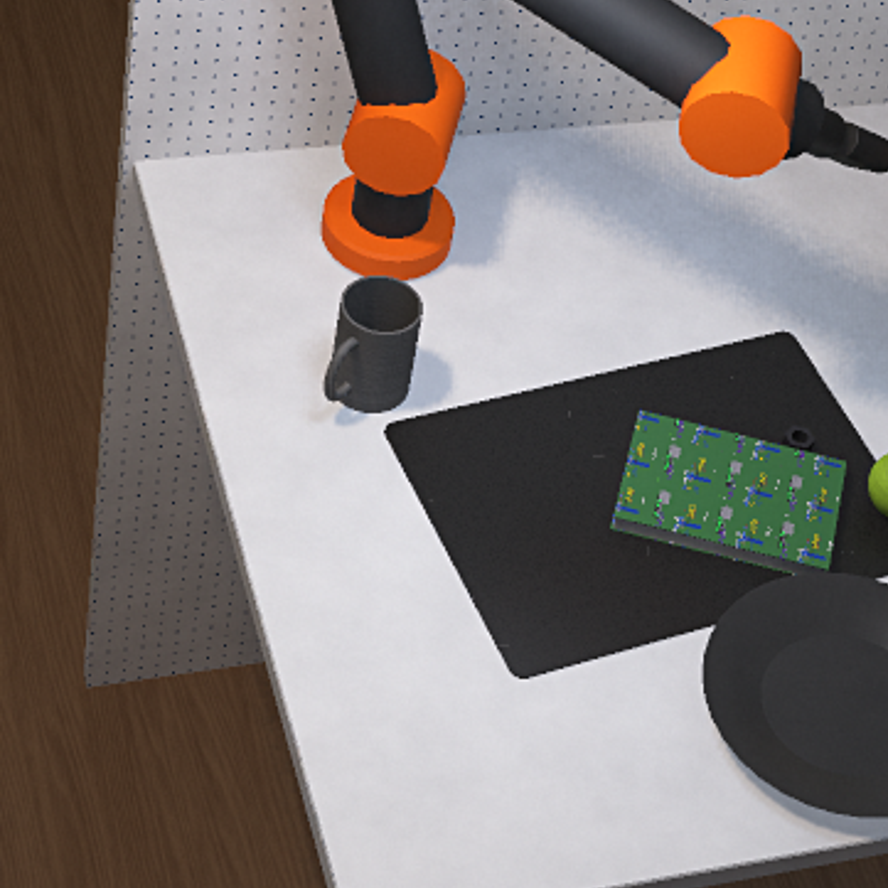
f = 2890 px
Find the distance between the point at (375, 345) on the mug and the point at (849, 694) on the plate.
0.53 m
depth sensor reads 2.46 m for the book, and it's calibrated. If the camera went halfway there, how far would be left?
1.23 m
